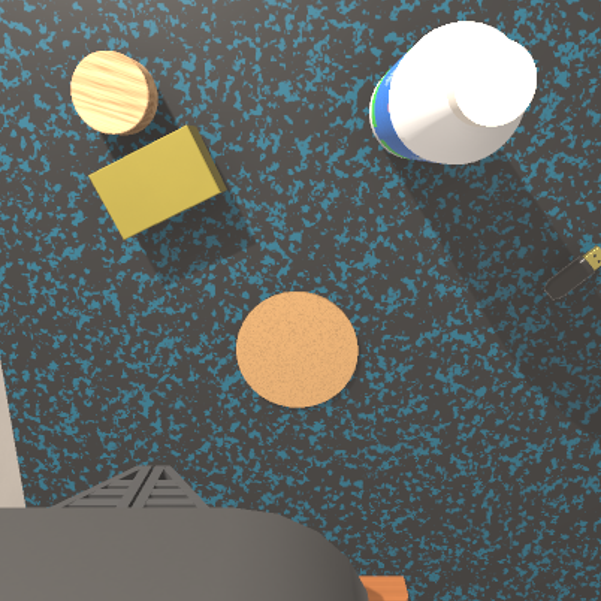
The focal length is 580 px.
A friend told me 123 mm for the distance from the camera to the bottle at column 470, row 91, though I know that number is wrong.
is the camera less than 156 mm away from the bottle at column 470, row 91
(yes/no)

No.

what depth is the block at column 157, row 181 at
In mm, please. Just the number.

371

